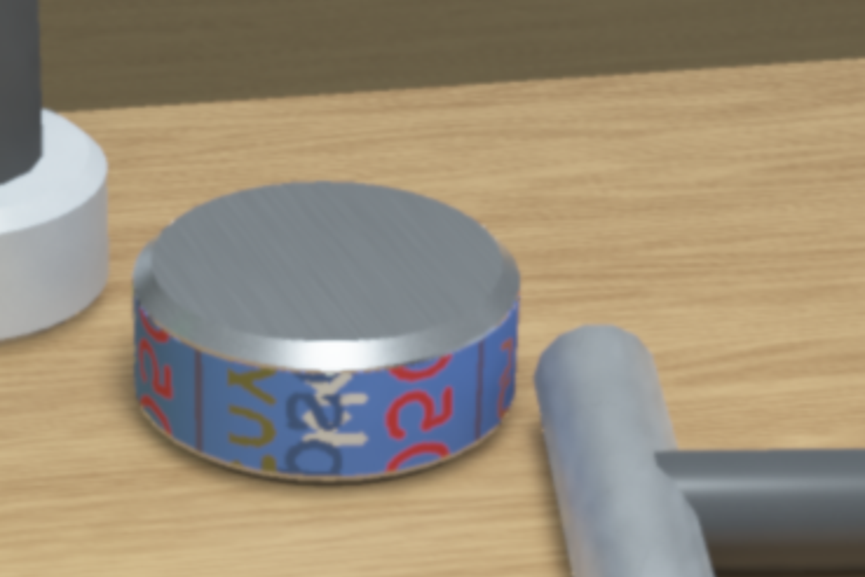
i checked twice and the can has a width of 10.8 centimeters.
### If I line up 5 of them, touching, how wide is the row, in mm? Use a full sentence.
That comes to 540 mm.

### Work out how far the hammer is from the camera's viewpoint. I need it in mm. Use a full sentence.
The depth at the hammer is 826 mm.

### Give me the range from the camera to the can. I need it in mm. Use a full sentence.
The depth at the can is 869 mm.

